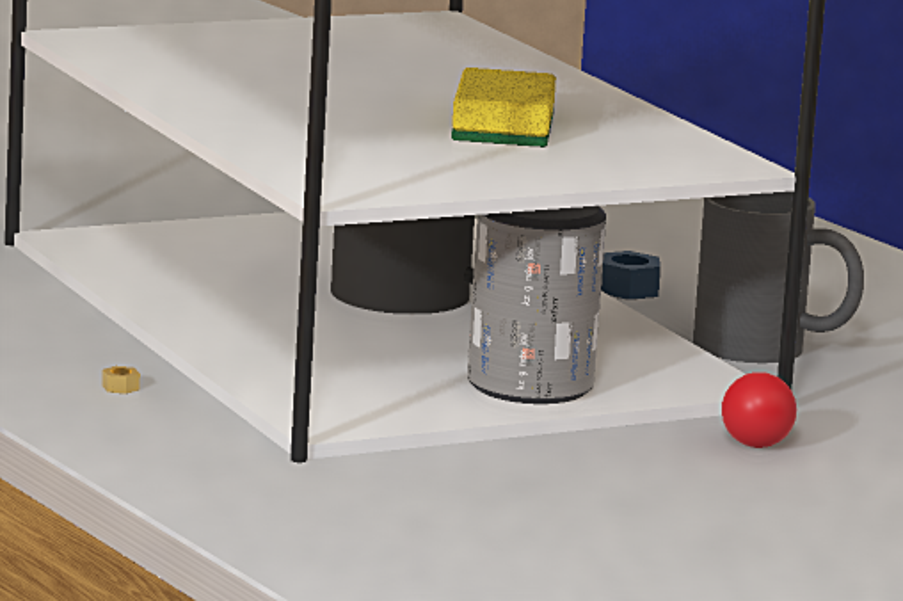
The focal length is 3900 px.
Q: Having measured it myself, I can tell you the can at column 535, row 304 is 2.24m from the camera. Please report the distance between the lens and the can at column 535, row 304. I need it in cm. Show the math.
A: Depth ≈ 224.0 cm, as given
There's nothing to calculate: the depth is 224.0 cm.
